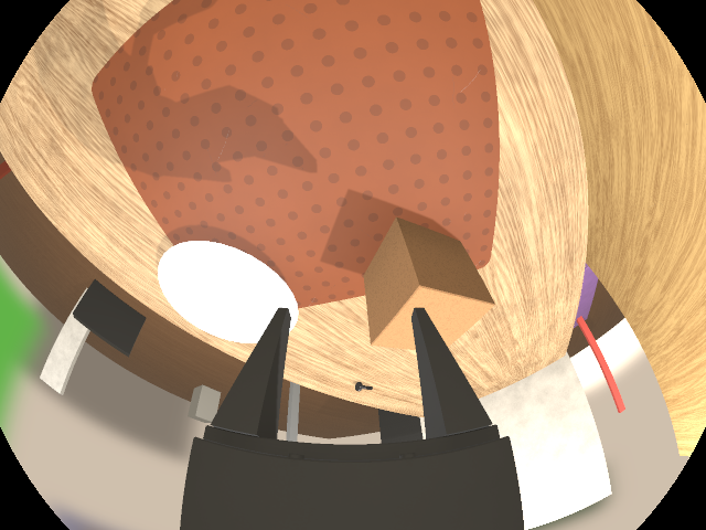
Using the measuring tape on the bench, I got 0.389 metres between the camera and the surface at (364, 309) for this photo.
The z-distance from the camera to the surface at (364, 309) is 0.389 metres.
